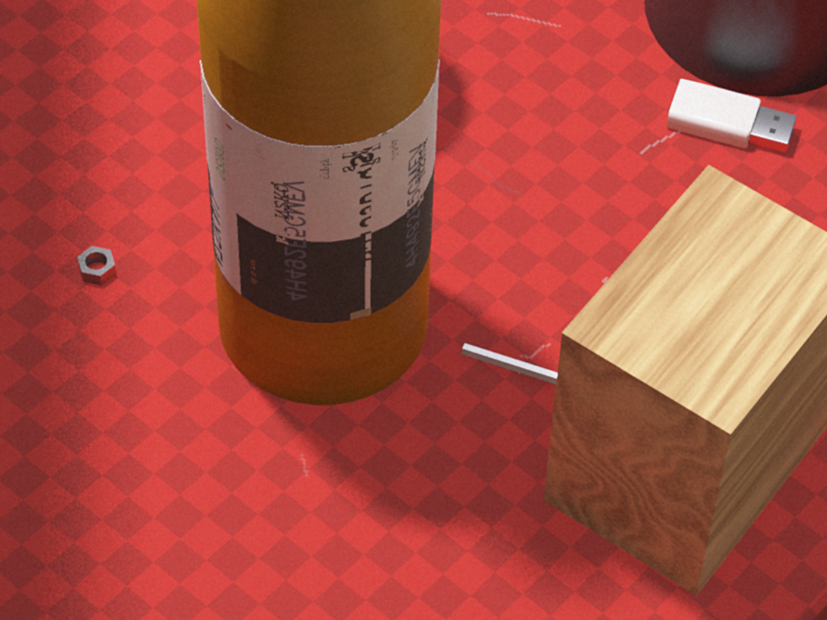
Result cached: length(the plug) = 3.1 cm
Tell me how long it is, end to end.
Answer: 3.1 cm
